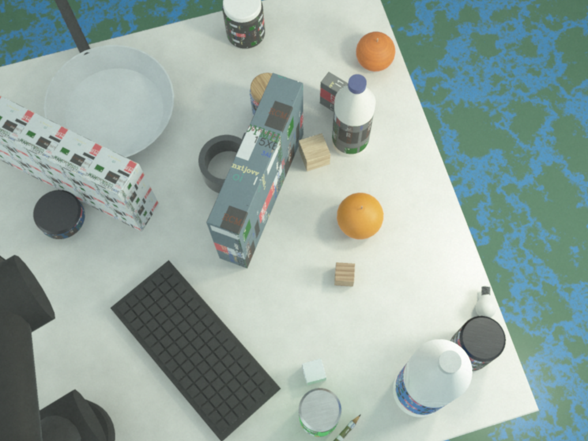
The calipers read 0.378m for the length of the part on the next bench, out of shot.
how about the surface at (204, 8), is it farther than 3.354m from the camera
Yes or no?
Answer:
no
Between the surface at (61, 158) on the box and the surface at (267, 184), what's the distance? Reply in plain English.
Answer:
I'd say 0.334m.
